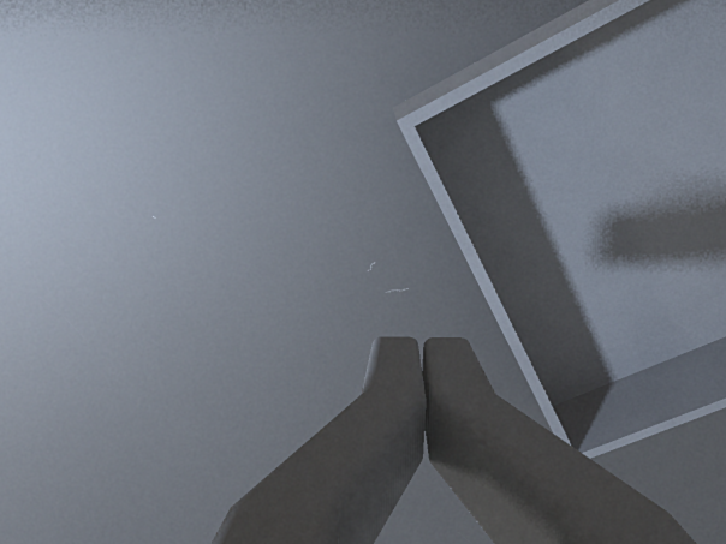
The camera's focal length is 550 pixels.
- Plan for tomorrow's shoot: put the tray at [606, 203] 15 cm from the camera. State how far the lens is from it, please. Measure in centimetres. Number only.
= 17.6
